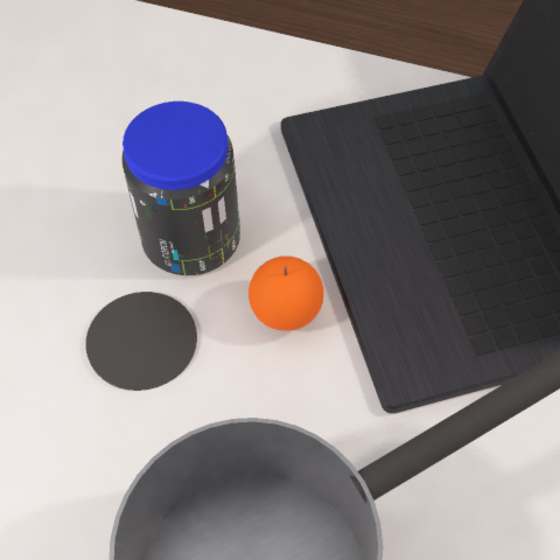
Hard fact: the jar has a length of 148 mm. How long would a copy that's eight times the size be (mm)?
Going by the figure you gave, it's 1184 mm.

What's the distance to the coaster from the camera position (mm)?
Depth: 773 mm.

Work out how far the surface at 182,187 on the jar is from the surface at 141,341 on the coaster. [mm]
141 mm

